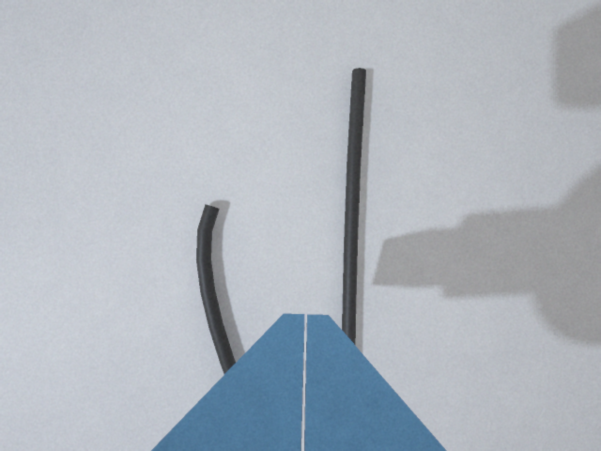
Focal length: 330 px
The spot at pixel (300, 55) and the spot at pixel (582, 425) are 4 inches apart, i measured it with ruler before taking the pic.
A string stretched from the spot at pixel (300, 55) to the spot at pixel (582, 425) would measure 4 inches.
